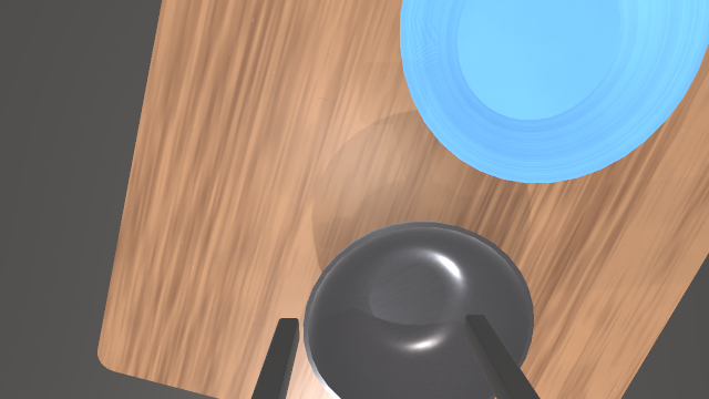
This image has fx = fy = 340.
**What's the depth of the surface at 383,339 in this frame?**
0.26 m

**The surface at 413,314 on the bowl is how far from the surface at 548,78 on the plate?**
0.19 m

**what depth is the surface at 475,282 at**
0.24 m

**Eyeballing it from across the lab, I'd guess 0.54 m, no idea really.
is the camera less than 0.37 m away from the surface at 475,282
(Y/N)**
Y

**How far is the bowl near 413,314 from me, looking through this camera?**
0.26 m

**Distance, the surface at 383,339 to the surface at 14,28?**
0.32 m

